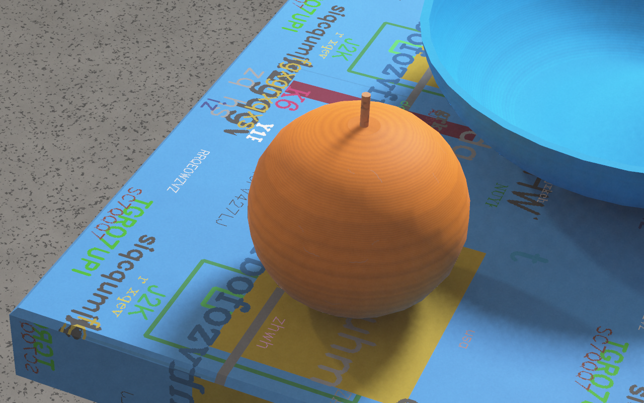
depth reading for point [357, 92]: 55 centimeters
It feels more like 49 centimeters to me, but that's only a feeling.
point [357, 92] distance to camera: 55 centimeters
